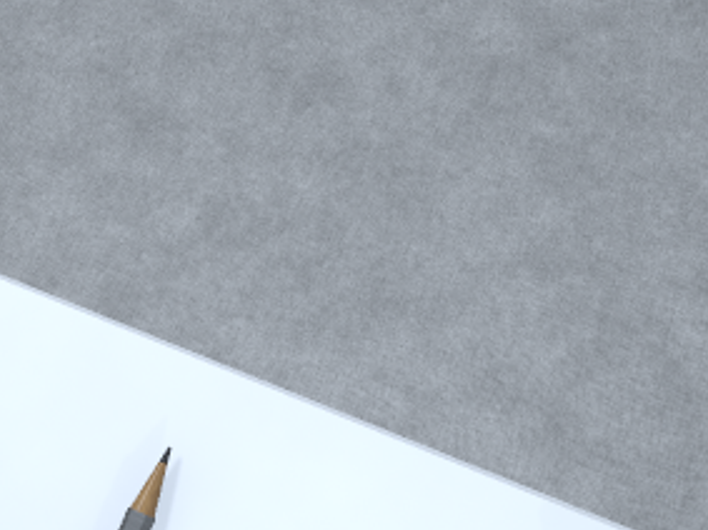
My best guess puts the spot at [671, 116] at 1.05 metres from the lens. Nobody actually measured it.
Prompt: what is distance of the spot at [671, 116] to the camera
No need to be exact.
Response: 1.07 metres.

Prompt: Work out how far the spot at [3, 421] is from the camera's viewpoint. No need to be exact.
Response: 0.34 metres.

